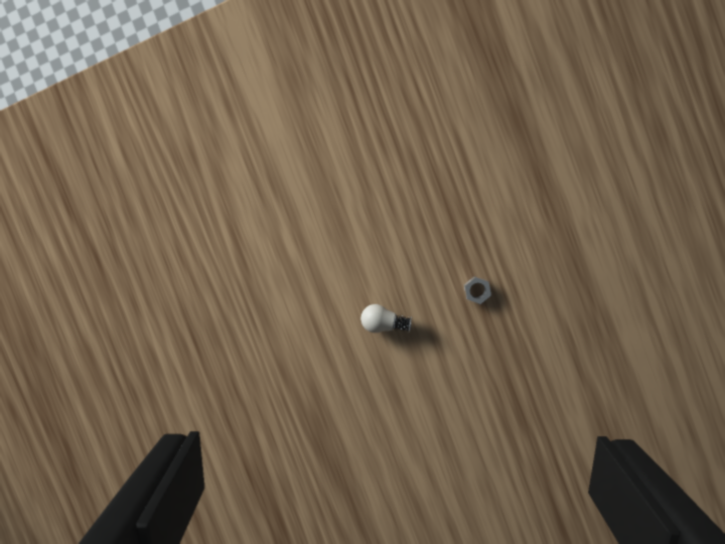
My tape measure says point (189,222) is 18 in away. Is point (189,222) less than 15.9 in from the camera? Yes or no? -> No
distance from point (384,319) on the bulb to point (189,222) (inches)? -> Around 8 in
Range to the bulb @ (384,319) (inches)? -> Around 16.5 in
